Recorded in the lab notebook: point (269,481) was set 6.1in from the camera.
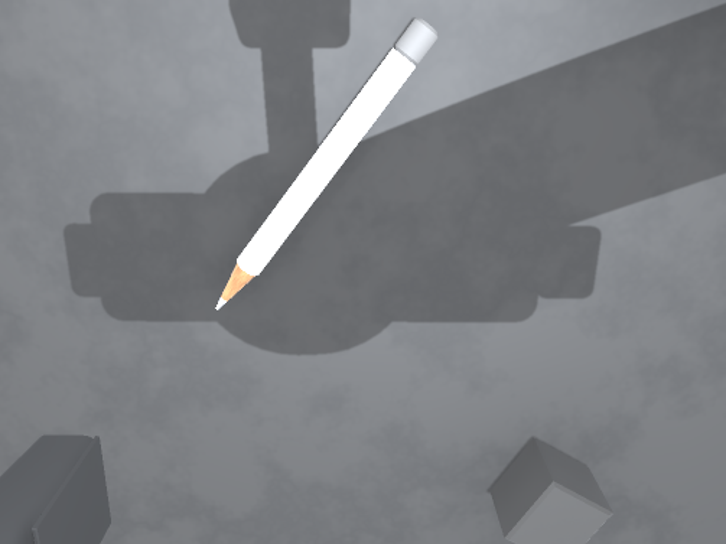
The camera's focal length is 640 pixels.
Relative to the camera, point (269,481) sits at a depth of 6.1in.
